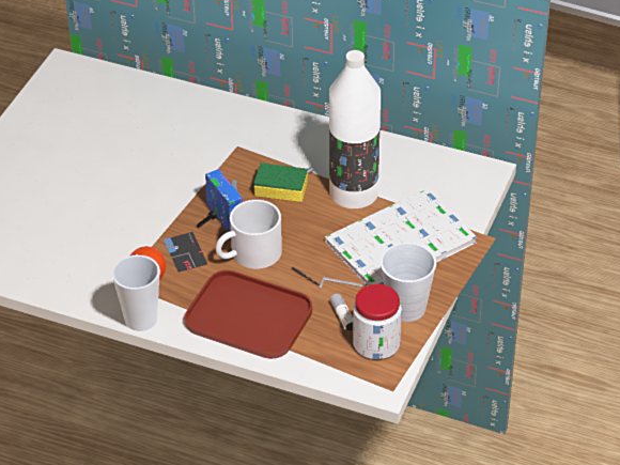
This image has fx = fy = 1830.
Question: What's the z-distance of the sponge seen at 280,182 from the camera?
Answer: About 3.25 m.

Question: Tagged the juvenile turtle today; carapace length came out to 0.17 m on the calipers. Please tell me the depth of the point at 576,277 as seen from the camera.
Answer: About 4.31 m.

